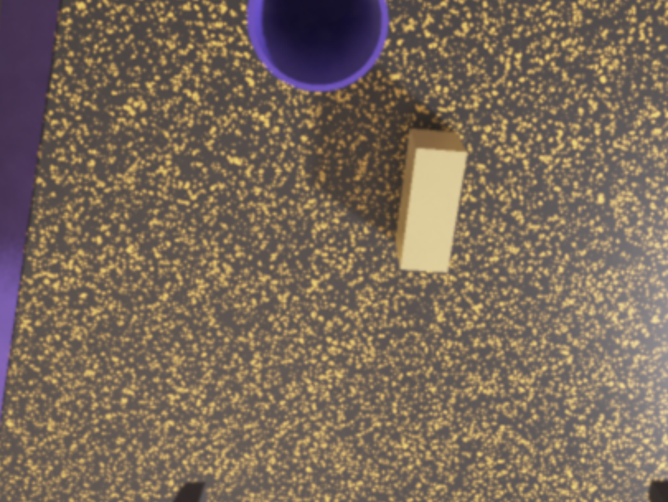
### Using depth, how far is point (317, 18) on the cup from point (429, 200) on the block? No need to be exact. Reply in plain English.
From point (317, 18) on the cup to point (429, 200) on the block it is 0.13 m.

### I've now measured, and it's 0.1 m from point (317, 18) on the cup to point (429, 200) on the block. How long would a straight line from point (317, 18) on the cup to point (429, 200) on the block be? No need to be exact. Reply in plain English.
The segment joining point (317, 18) on the cup and point (429, 200) on the block has a length of 0.1 m.

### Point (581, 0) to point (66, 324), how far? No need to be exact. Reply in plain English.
Taking depth into account, point (581, 0) and point (66, 324) are 0.32 m apart.

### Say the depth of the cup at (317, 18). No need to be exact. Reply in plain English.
The cup at (317, 18) has a depth from the camera of 0.36 m.

